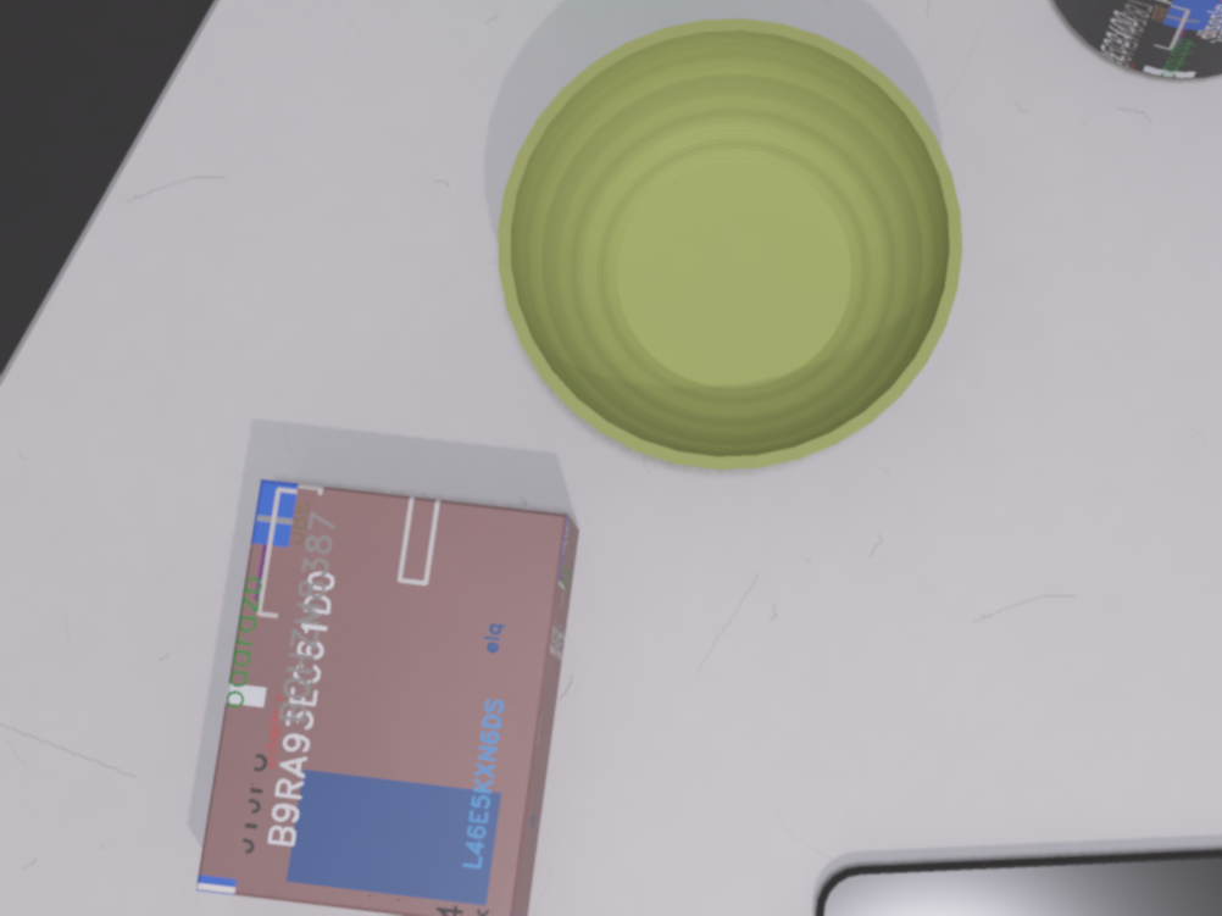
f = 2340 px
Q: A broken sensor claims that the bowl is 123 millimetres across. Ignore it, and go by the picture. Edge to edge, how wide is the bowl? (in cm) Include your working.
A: Depth ≈ 54.0 cm
Edge pixels: (498, 243), (961, 243)
Size in pixels = 961 - 498 = 463 px
Real size = depth * size in pixels / focal length = 54.0 * 463 / 2340 = 10.7 cm
